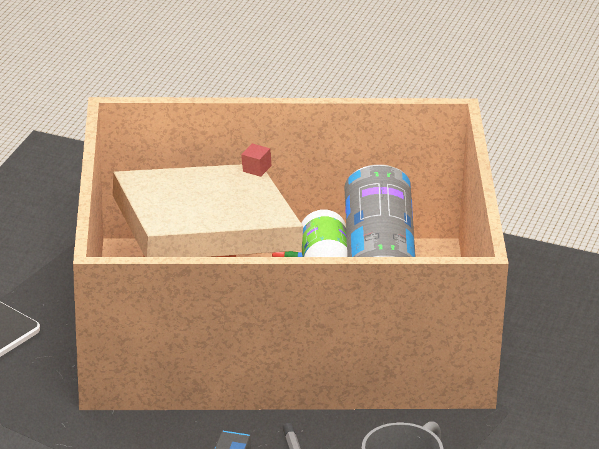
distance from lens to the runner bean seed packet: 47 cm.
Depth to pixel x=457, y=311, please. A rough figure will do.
about 214 cm

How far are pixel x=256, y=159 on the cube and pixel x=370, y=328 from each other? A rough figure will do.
about 26 cm

